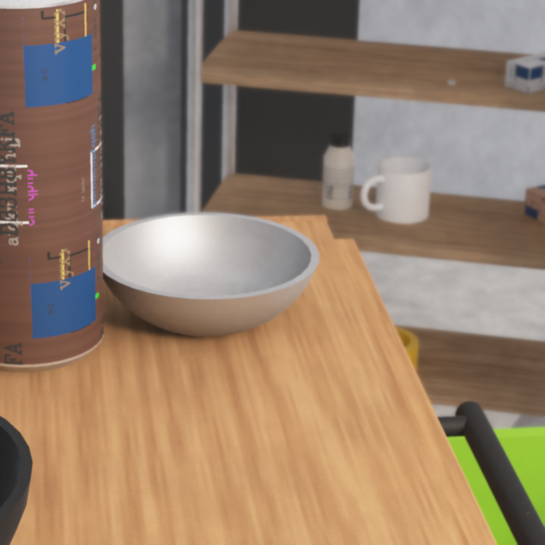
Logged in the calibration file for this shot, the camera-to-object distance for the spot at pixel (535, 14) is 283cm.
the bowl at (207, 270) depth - 50cm.
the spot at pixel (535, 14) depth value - 283cm.
